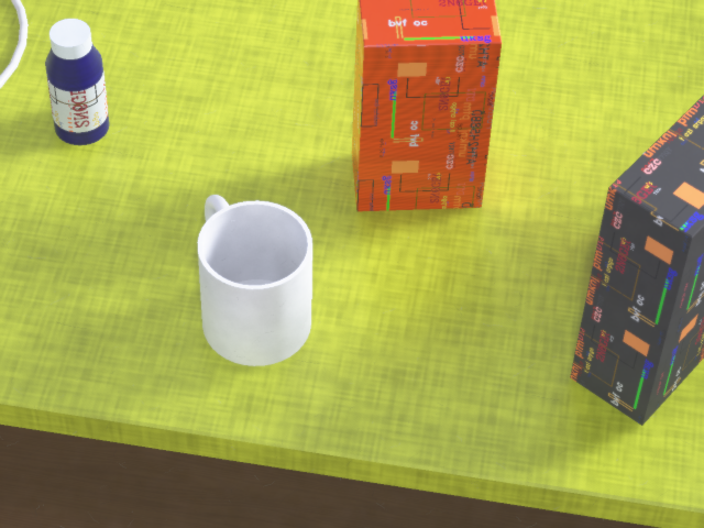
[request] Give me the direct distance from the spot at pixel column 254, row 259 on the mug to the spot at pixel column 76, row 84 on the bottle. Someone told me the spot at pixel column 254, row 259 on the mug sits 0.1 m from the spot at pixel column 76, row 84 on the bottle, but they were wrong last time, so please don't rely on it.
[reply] 0.2 m.
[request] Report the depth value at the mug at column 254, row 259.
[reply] 1.32 m.
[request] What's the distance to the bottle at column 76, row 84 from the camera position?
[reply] 1.37 m.
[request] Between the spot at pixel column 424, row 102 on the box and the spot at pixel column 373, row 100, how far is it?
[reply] 0.04 m.
